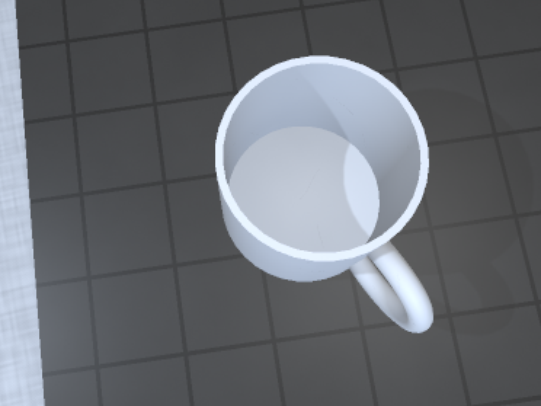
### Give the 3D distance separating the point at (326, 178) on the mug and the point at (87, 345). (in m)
0.138 meters

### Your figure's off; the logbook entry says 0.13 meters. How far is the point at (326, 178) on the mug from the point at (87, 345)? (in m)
0.13 meters

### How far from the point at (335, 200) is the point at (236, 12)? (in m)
0.106 meters

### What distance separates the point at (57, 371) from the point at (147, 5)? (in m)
0.179 meters

